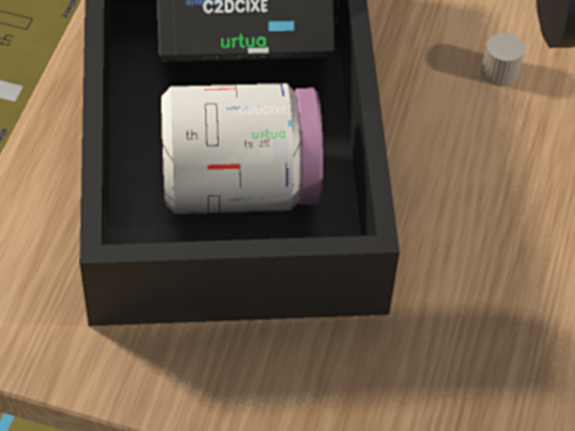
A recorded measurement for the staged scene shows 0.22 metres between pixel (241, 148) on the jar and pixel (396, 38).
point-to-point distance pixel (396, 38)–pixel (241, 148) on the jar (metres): 0.22
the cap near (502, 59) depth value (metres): 1.096
